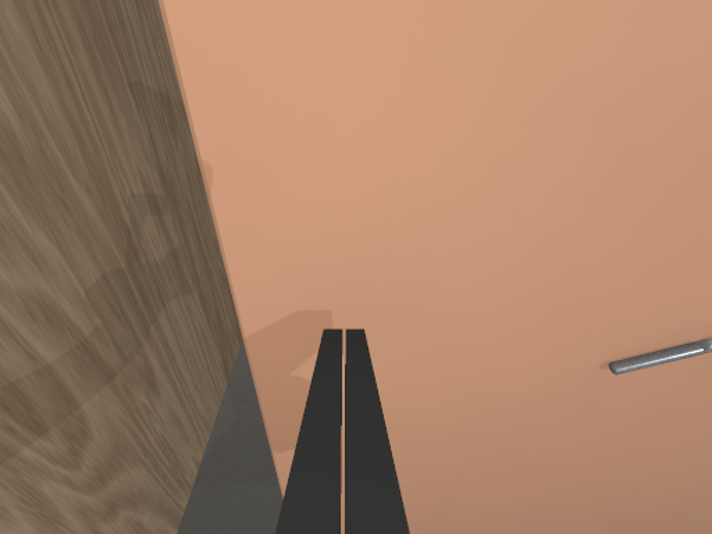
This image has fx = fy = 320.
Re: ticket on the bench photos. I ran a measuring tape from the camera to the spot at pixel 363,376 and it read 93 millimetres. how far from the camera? 93 millimetres
